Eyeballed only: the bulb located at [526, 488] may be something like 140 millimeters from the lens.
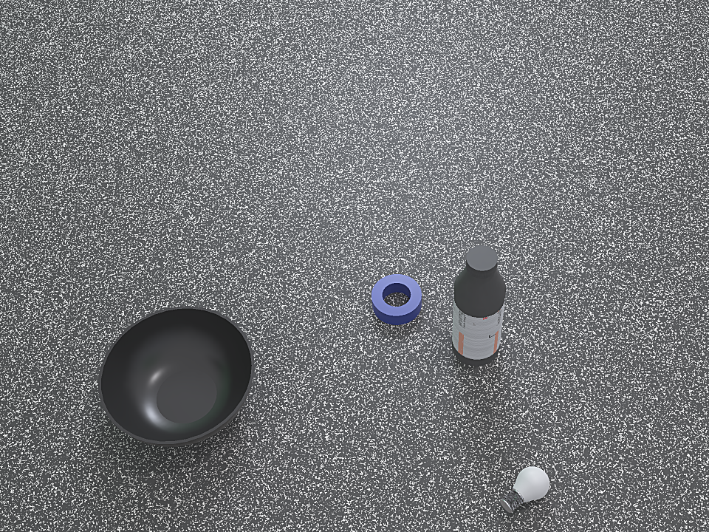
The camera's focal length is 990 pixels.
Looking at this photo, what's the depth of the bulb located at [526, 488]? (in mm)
956 millimeters
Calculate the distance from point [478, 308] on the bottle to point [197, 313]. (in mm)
307 millimeters
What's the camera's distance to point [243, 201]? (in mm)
1223 millimeters
